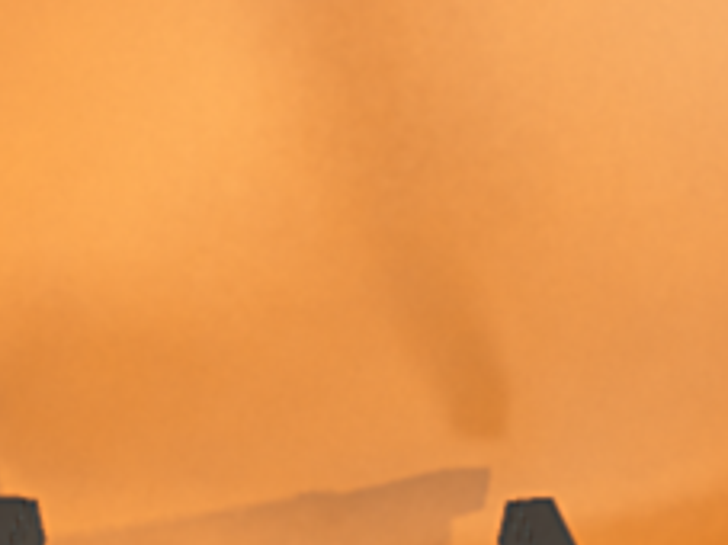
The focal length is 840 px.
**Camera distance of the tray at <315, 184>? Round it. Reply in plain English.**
The camera is separated from the tray at <315, 184> by 4 inches.

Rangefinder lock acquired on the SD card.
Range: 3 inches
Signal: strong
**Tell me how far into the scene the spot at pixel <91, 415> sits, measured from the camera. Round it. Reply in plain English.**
The camera sees the spot at pixel <91, 415> at a depth of 5 inches.

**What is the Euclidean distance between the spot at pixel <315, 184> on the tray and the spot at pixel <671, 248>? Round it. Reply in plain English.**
As the crow flies, the spot at pixel <315, 184> on the tray to the spot at pixel <671, 248> is 2 inches.

